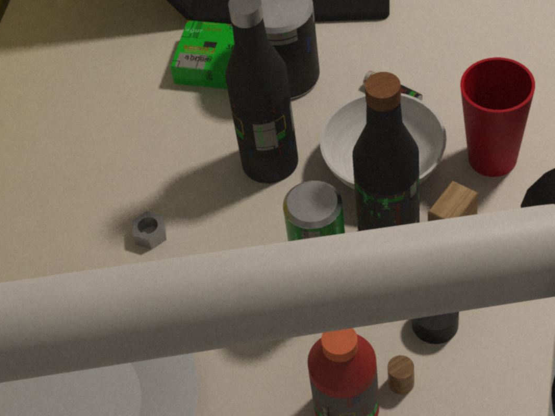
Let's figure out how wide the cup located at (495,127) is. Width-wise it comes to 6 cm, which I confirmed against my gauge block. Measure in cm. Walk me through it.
Real size = 6.0 cm (from the question)
There's nothing to calculate: the width is 6.0 cm.
